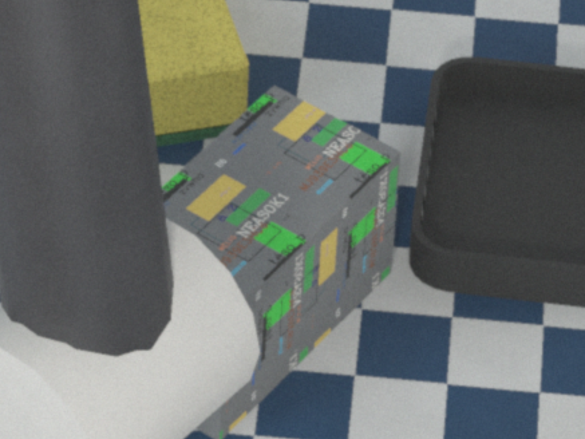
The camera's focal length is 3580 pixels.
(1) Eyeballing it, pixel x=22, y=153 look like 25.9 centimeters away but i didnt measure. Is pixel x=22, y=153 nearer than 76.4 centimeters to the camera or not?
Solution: No.
